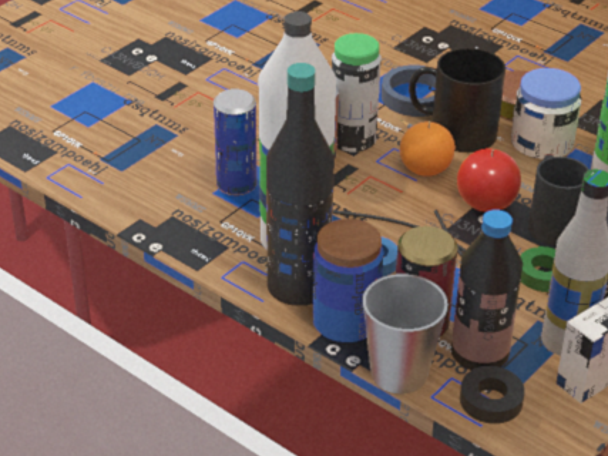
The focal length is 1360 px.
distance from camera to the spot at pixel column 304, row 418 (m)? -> 2.66 meters
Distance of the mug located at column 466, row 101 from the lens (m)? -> 1.79 meters
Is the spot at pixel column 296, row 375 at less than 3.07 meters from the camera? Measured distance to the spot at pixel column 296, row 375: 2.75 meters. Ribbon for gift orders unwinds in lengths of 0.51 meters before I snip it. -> yes
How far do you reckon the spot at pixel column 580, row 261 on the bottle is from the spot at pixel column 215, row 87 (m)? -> 0.7 meters
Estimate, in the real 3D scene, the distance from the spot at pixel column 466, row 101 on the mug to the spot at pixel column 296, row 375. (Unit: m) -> 1.09 meters
